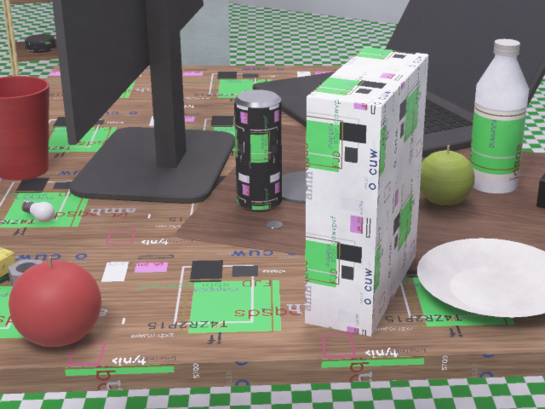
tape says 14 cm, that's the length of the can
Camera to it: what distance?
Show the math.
Actual size ~ 14.0 cm (from the question)
Endpoints: (258, 89), (258, 211)
Apparent size = 211 - 89 = 122 px
Focal length ~ 920 px
Depth = focal length * actual size / apparent size = 920 * 14.0 / 122 = 105.6 cm
